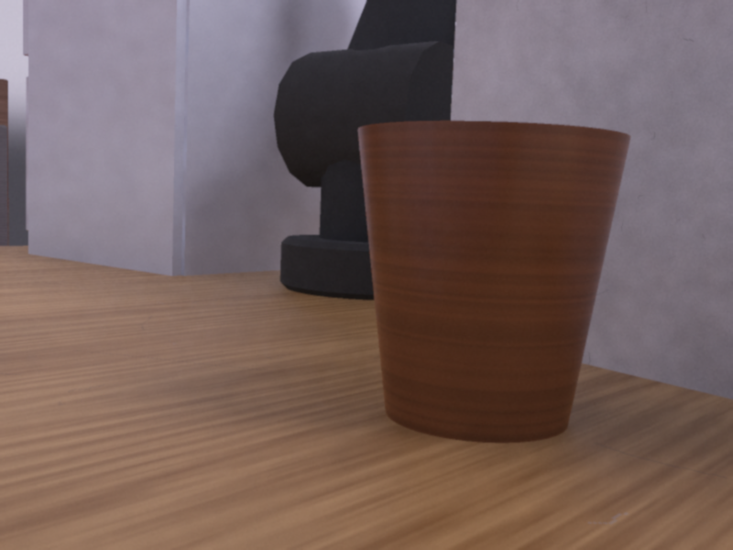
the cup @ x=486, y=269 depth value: 0.2 m.
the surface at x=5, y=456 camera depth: 0.185 m.
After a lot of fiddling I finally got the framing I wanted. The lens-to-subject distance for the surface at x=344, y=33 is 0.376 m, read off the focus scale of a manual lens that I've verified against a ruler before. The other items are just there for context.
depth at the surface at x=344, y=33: 0.376 m.
